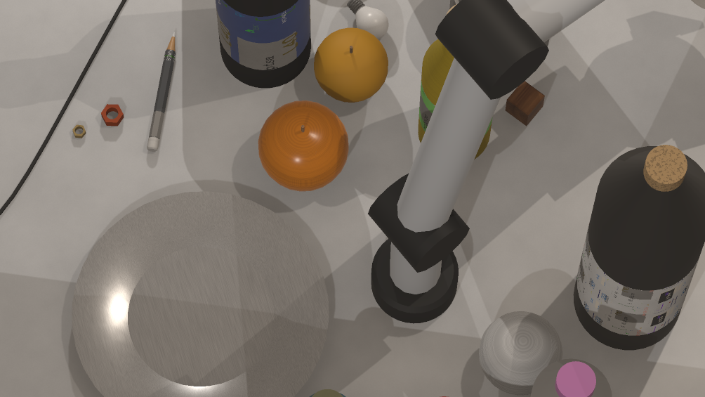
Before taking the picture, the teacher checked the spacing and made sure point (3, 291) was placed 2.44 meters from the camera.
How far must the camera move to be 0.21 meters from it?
That would be 2.23 meters.
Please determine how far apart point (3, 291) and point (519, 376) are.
0.43 meters
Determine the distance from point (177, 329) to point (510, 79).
0.49 meters
